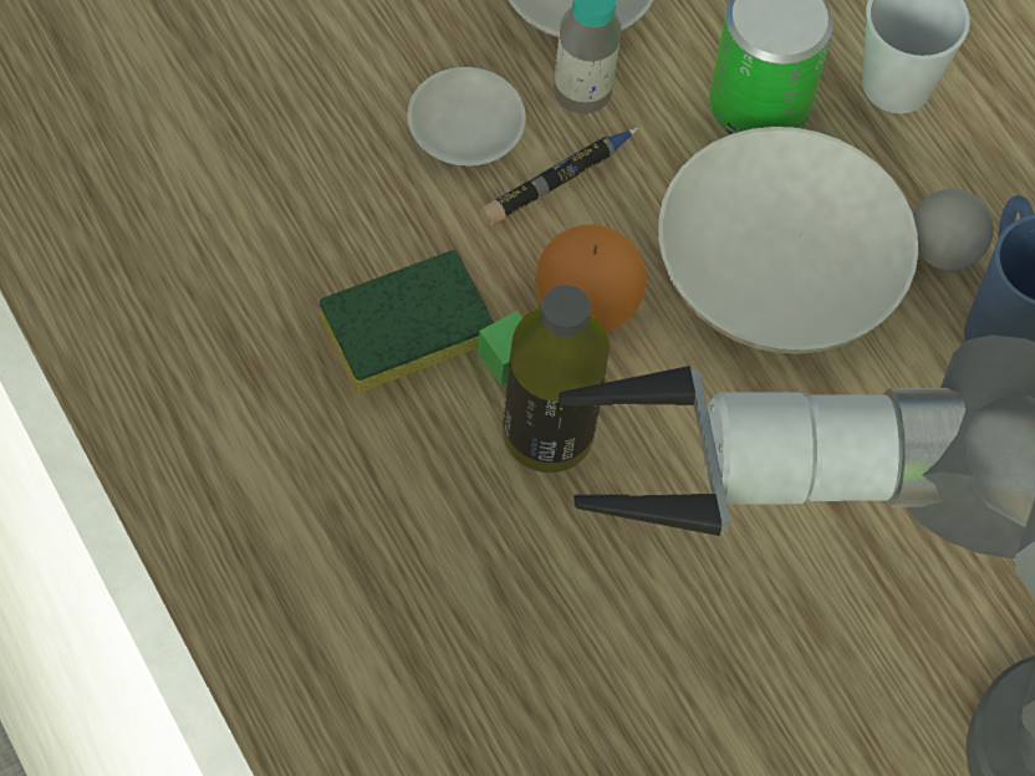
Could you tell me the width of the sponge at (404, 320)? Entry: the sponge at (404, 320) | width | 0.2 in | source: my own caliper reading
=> 0.2 in can't be right. It looks like about 0.2 feet.
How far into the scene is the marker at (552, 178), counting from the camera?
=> Looks like 6.4 feet.
